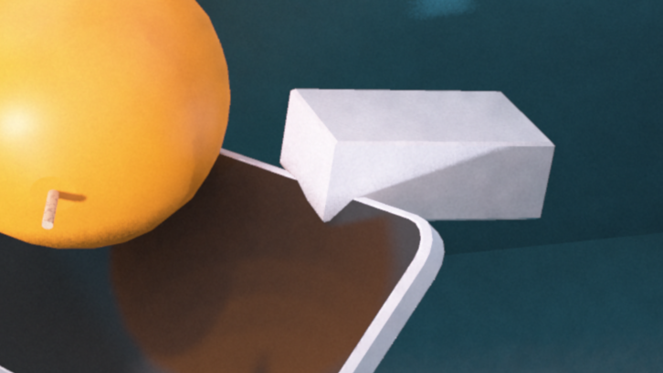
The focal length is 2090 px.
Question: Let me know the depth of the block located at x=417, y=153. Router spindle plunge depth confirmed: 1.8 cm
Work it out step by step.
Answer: Actual size ≈ 6.5 cm
Edge pixels: (281, 155), (552, 158)
Apparent size = √((552 - 281)² + (158 - 155)²) = 271 px
Distance = focal length × actual size / apparent size = 2090 × 6.5 / 271 = 50.1 cm
